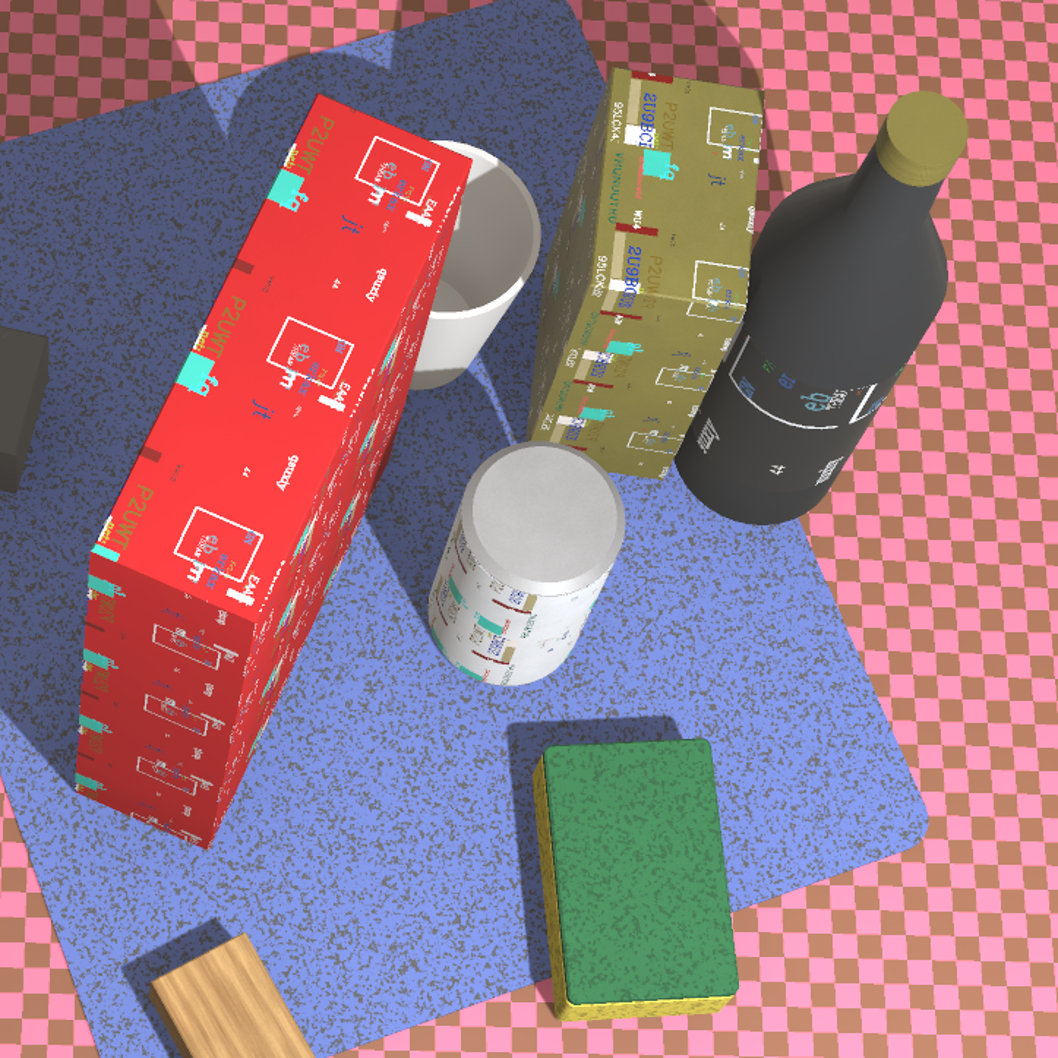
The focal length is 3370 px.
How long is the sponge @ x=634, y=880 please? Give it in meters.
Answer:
0.11
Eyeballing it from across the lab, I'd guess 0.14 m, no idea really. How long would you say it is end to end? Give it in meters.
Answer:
0.11
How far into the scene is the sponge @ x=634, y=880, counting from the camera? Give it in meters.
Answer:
1.37
